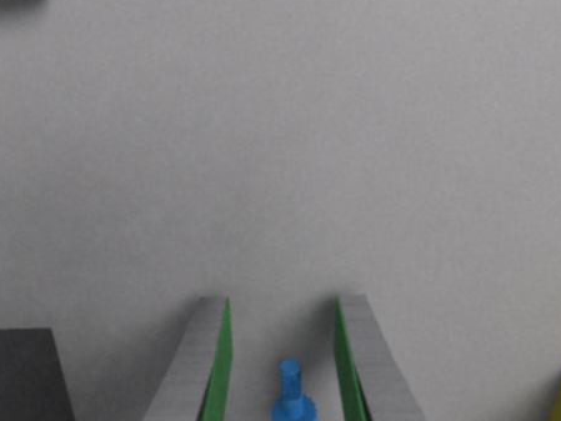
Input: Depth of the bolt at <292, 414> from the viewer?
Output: 122 millimetres
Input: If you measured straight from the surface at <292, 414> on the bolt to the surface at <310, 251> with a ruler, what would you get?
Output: 51 millimetres
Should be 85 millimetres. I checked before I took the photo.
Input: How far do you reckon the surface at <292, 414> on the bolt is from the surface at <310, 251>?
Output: 85 millimetres
